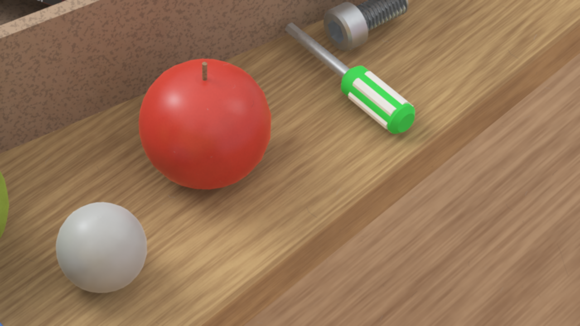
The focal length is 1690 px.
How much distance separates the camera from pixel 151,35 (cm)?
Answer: Pixel 151,35 has a depth from the camera of 87.7 cm.
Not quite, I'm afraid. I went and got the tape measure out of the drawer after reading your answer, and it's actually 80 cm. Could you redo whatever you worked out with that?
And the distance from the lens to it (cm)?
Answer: The z-distance from the camera to pixel 151,35 is 80 cm.
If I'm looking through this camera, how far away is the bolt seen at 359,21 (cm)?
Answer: The distance from the camera to the bolt seen at 359,21 is 83.6 cm.
